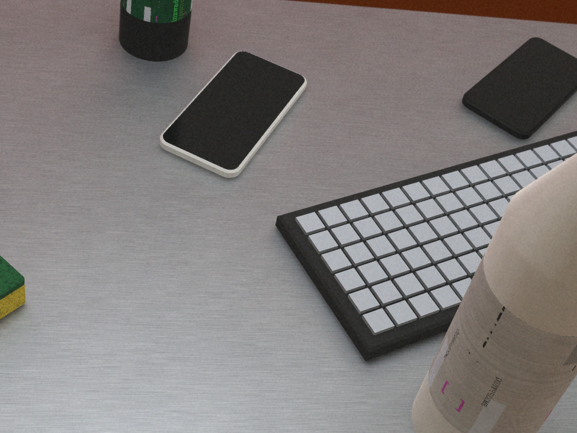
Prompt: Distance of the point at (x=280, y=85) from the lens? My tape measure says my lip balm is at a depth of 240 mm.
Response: About 821 mm.

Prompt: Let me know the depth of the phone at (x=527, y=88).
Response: About 877 mm.

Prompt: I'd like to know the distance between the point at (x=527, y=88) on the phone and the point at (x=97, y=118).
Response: About 384 mm.

